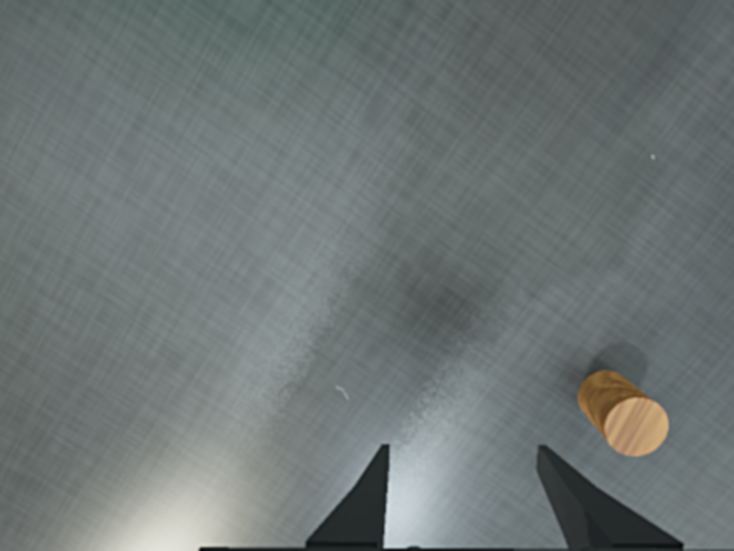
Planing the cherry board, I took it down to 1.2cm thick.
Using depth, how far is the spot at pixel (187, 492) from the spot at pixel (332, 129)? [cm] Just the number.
21.6
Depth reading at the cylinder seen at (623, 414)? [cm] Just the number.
16.4
